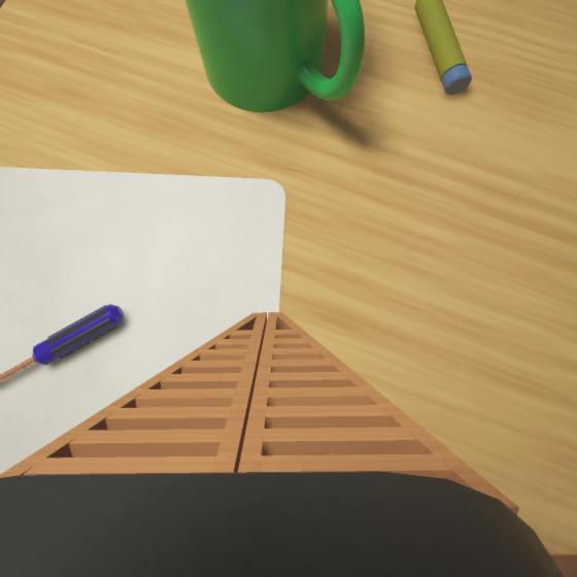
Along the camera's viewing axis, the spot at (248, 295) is 19.7cm out.
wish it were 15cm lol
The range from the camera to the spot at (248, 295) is 19.7cm.
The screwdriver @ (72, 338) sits 18cm from the camera.
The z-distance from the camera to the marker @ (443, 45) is 21.4cm.
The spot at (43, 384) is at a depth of 18.7cm.
